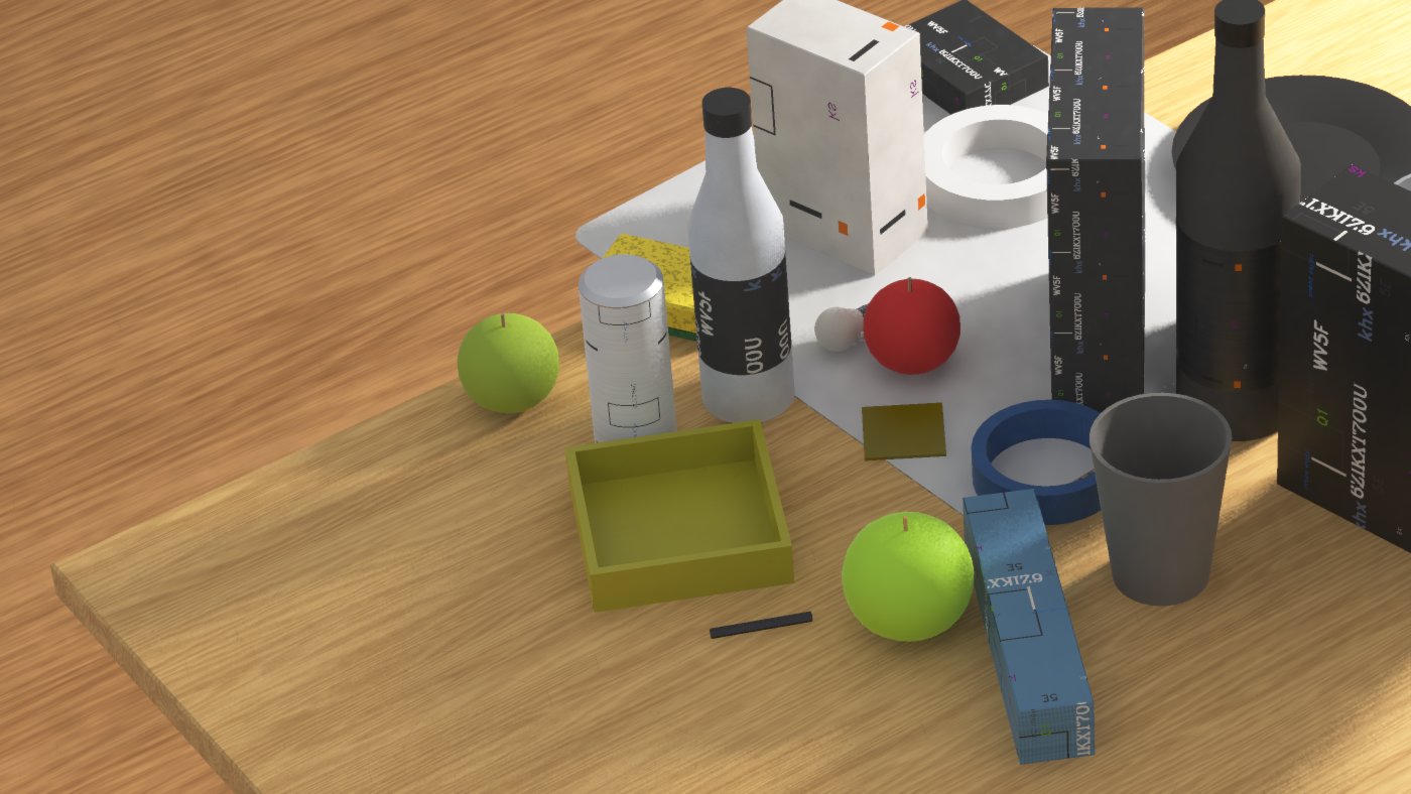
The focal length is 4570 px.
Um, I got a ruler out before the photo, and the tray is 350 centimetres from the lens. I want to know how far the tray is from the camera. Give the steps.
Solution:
Depth = 350.0 cm (given)
So the depth is 350.0 cm.
